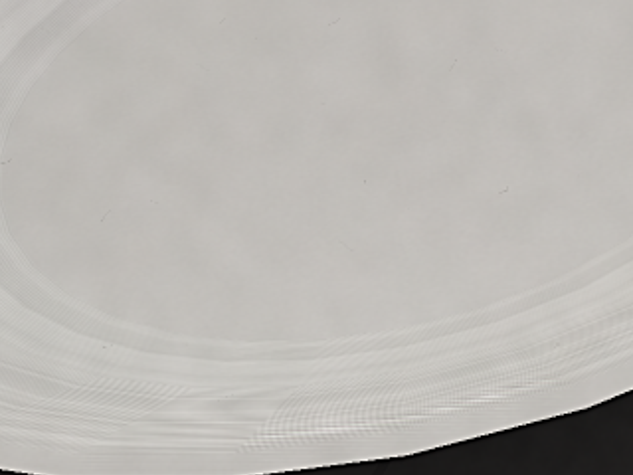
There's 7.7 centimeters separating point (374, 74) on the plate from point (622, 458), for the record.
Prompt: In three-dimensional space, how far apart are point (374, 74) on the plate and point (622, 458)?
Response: 7.7 centimeters

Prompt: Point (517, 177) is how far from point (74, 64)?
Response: roughly 7.8 centimeters

